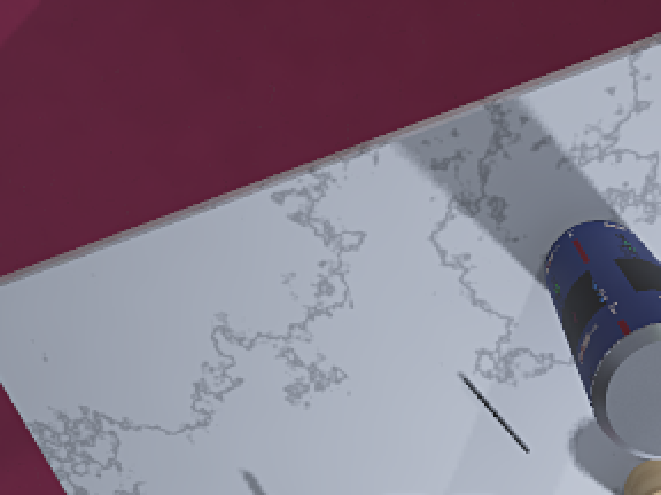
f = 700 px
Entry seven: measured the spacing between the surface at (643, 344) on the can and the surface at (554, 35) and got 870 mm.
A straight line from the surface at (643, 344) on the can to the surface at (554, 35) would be 870 mm long.
